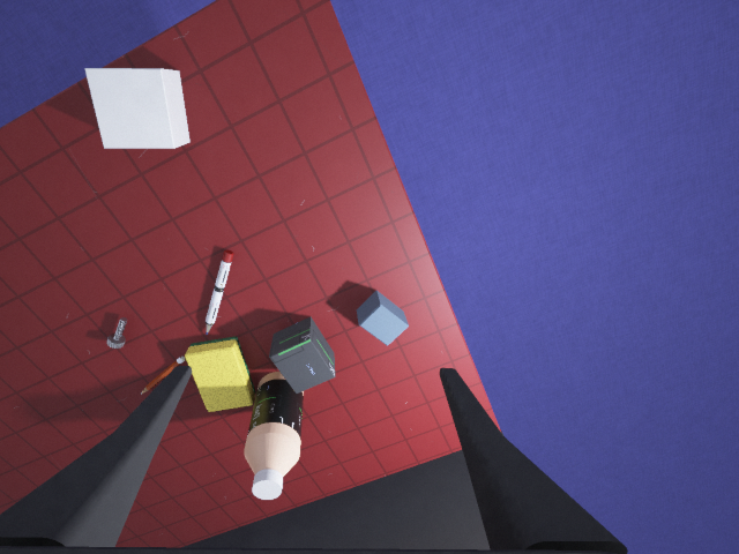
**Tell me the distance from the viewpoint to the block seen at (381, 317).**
44.8 centimetres

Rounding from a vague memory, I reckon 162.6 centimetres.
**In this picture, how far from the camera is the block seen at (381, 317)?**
44.8 centimetres

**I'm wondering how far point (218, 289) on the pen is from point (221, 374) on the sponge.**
11.3 centimetres

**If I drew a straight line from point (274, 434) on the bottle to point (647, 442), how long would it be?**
217.3 centimetres

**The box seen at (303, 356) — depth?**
44.5 centimetres

